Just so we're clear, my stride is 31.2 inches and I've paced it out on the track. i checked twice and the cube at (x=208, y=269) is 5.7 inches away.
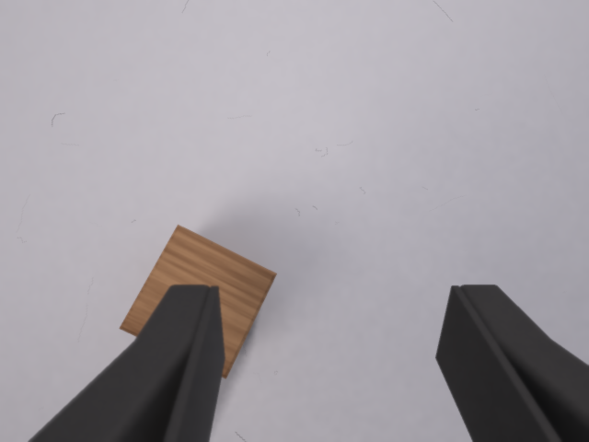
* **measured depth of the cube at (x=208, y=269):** 5.7 inches
